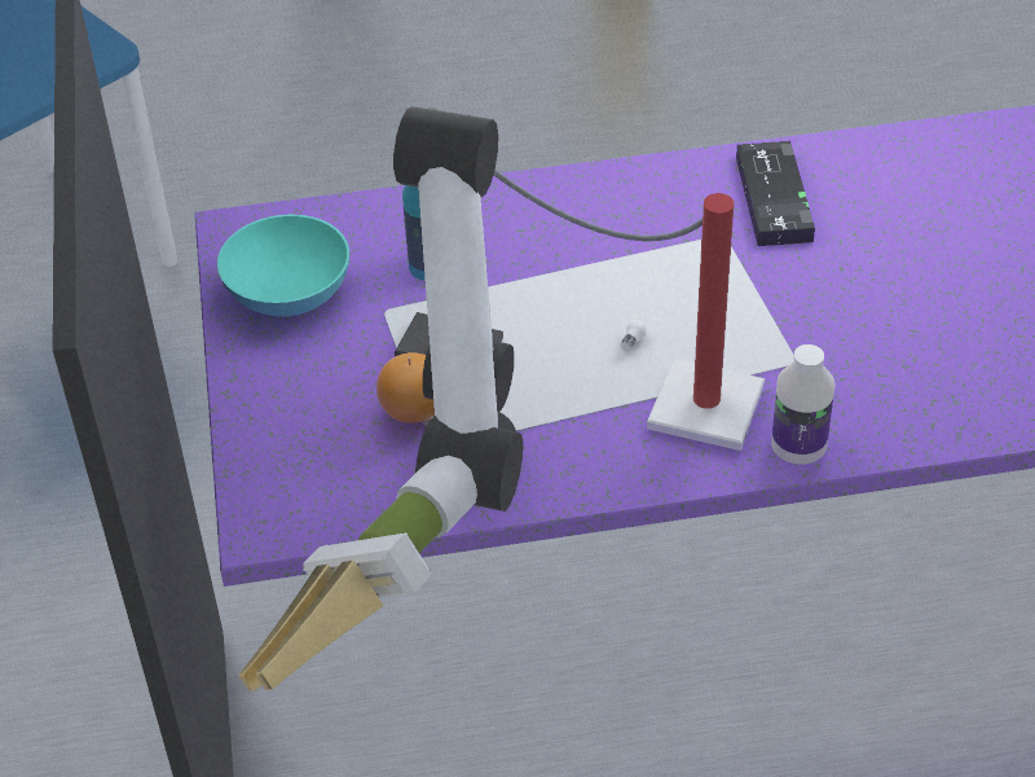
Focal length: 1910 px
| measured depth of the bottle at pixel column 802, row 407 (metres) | 1.92 |
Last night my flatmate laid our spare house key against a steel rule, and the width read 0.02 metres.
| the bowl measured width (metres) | 0.15 |
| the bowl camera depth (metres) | 2.21 |
